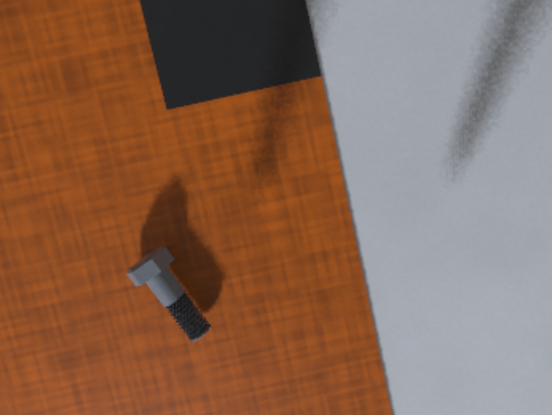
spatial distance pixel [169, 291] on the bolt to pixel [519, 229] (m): 0.083
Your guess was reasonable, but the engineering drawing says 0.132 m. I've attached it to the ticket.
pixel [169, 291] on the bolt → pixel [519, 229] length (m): 0.132
